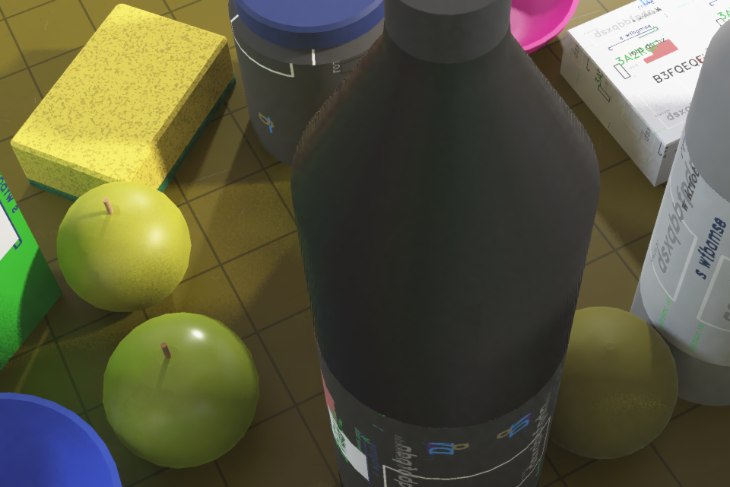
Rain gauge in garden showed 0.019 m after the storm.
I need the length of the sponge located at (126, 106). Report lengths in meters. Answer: 0.117 m
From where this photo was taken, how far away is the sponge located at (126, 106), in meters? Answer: 0.604 m
